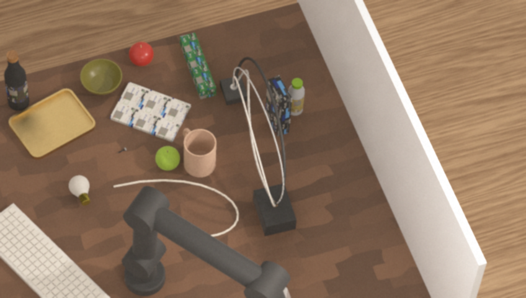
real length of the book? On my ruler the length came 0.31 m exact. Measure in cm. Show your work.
Real span = 31.0 cm (given)
No estimate is needed, so the answer is 31.0 cm.
